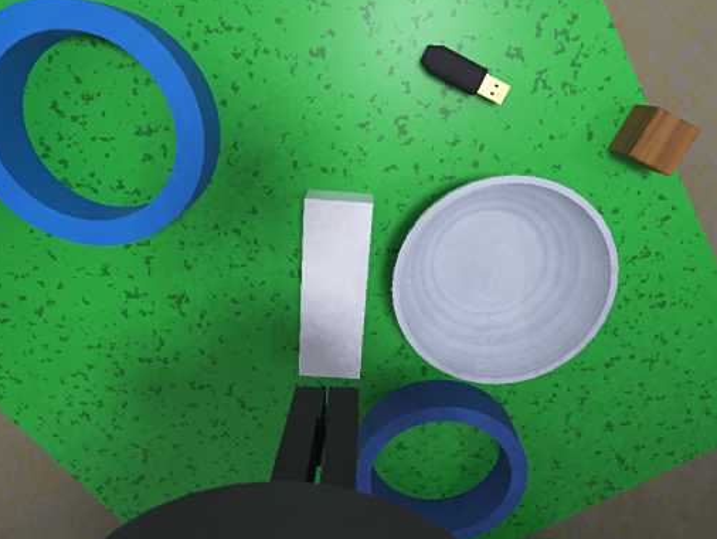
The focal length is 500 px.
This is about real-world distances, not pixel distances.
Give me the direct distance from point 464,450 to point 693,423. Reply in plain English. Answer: About 5.2 inches apart.
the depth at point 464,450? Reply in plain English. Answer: Roughly 11.6 inches from the viewpoint.
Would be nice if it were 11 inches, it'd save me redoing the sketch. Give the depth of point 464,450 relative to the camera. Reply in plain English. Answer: About 11.6 inches.
